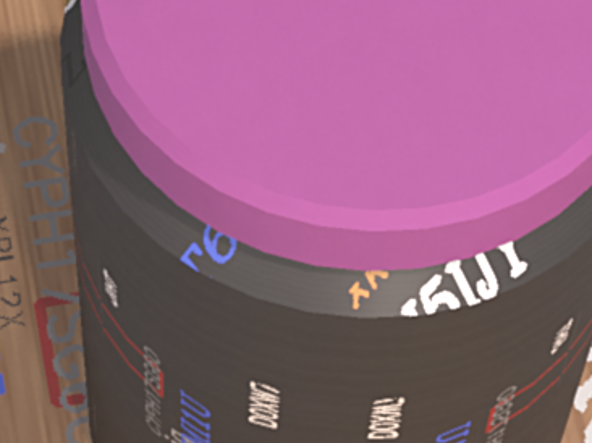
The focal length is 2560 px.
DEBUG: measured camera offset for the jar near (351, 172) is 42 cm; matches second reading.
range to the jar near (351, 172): 42 cm
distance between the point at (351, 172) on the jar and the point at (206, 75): 3 cm
